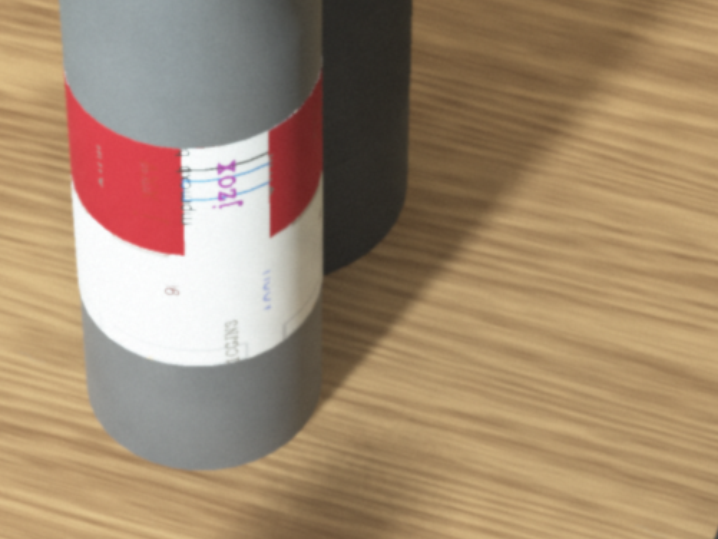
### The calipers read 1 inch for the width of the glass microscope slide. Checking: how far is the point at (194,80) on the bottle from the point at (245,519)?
5.4 inches

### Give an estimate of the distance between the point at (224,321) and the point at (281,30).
3.5 inches

